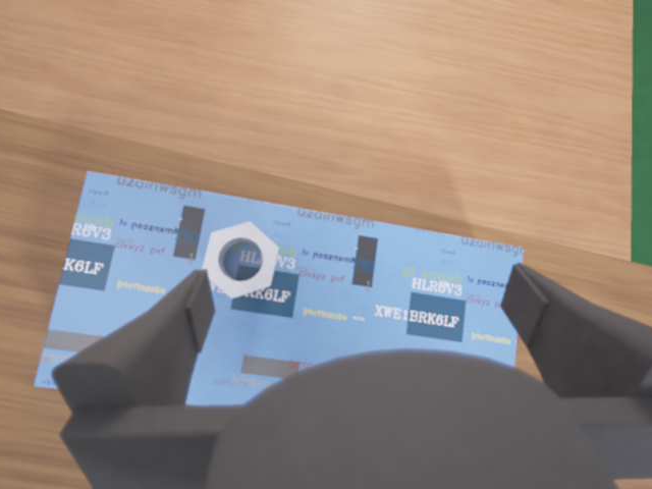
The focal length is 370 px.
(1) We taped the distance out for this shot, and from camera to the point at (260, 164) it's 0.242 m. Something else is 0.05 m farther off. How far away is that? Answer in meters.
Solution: Going by the figure you gave, it's 0.292 m.
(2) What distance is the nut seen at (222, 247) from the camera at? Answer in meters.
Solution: Along the camera's viewing axis, the nut seen at (222, 247) is 0.173 m out.
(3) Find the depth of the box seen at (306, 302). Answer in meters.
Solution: Seen from the camera, the box seen at (306, 302) lies at a depth of 0.191 m.
